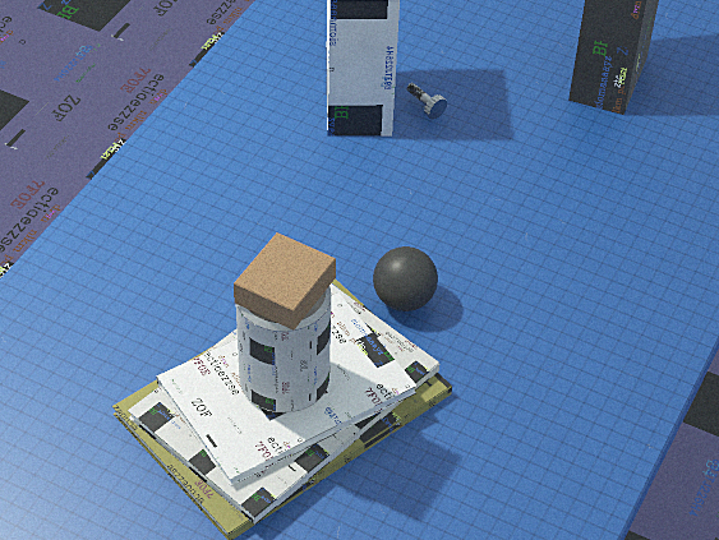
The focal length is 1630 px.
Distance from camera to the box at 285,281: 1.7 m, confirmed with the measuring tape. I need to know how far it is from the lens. 1.7 m
